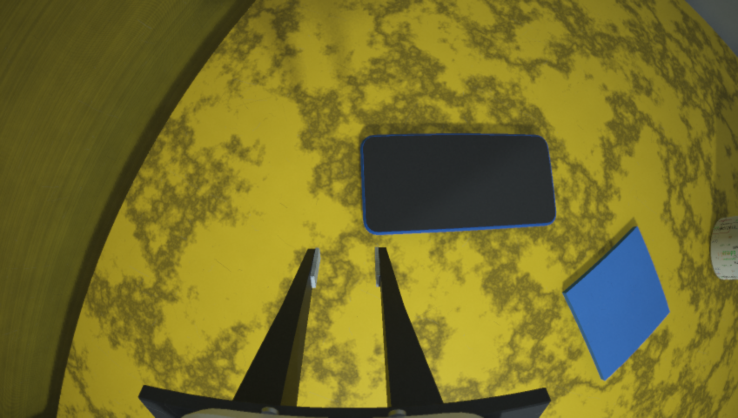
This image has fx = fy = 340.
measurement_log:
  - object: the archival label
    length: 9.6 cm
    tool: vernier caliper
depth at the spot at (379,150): 25.6 cm
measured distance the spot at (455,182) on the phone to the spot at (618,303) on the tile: 19 cm
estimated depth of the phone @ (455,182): 25.3 cm
